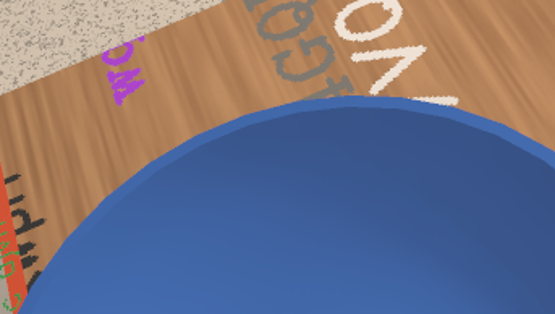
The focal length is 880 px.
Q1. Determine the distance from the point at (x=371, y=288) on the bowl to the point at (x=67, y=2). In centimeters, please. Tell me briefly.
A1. Roughly 13.6 cm in a straight line.

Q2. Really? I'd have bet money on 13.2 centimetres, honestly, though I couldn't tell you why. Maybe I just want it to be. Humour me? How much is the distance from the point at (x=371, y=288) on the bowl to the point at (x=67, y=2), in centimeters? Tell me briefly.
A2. Roughly 13.6 cm in a straight line.

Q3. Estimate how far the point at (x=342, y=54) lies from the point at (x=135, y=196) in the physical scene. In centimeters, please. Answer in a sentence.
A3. The distance is about 7.5 cm.

